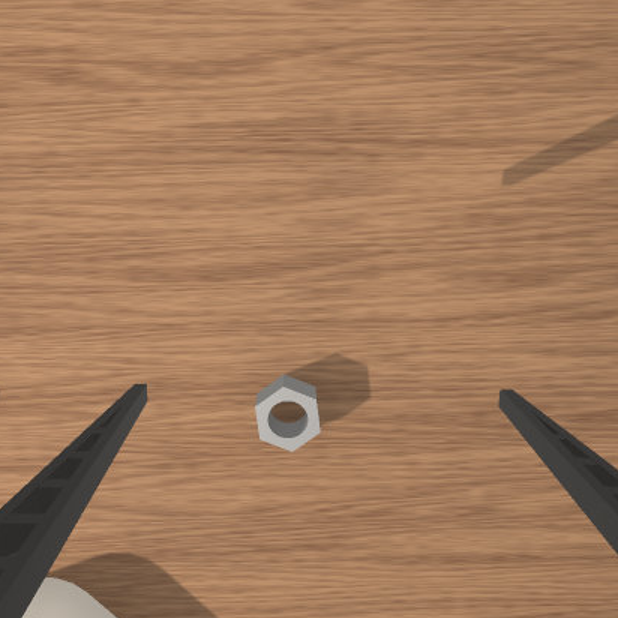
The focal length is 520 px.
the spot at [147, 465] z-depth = 23.9 cm
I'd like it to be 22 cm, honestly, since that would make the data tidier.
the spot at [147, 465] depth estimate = 23.9 cm
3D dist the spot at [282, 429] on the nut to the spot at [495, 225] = 12.4 cm
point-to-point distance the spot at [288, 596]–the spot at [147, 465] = 9.4 cm
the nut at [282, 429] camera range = 22.8 cm
